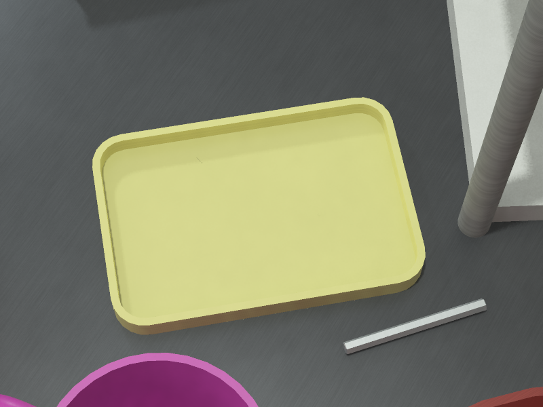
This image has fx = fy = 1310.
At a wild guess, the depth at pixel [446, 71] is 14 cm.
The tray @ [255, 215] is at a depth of 59 cm.
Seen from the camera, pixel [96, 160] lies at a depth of 59 cm.
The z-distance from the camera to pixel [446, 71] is 63 cm.
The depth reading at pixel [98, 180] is 59 cm.
